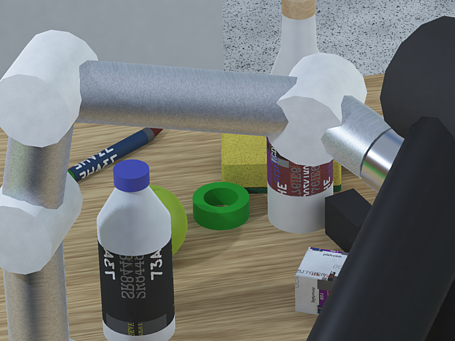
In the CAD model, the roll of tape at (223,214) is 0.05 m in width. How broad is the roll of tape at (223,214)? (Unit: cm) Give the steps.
Actual size = 5.0 cm, as given
So the width is 5.0 cm.
